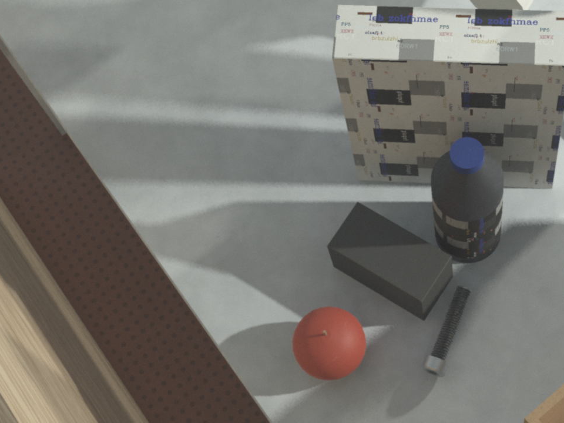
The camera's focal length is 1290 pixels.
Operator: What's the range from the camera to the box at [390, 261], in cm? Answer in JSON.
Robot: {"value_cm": 125}
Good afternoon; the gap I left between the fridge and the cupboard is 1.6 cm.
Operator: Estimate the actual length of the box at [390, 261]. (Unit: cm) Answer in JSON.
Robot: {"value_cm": 12}
